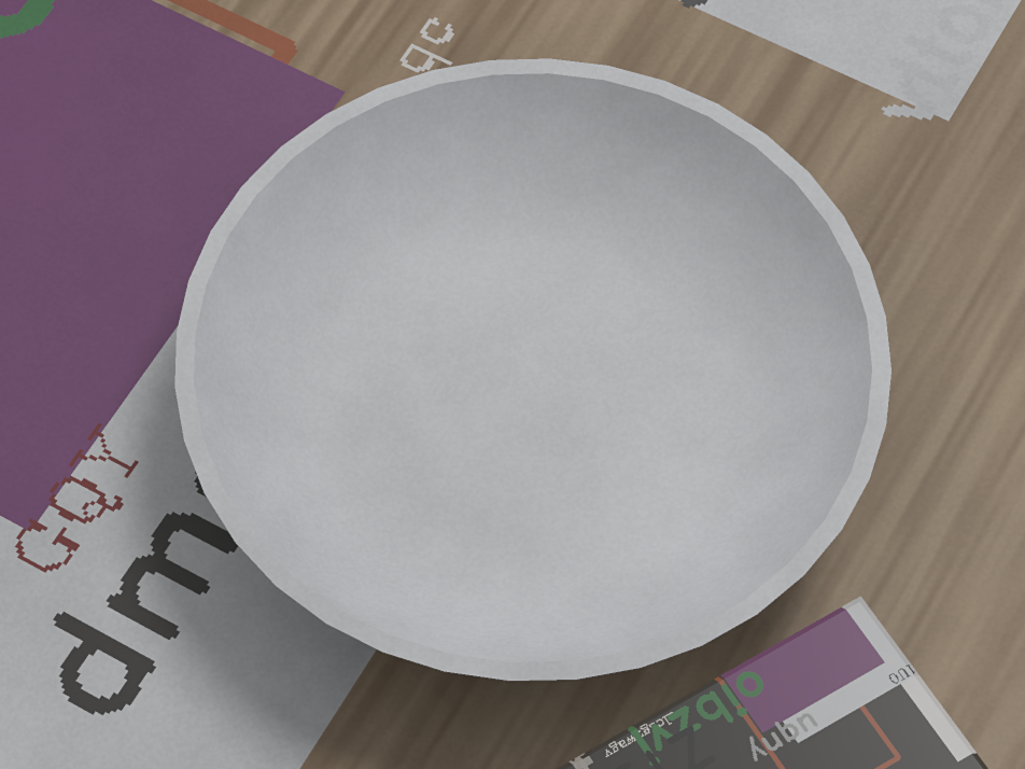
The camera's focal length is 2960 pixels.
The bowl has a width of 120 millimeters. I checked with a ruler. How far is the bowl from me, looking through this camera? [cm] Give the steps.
Real size ≈ 12.0 cm (given)
Opposite edges: (175, 378), (889, 360)
Apparent size = √((889 − 175)² + (378 − 360)²) = 714 px
Depth = focal length × real size / apparent size = 2960 × 12.0 / 714 = 49.7 cm
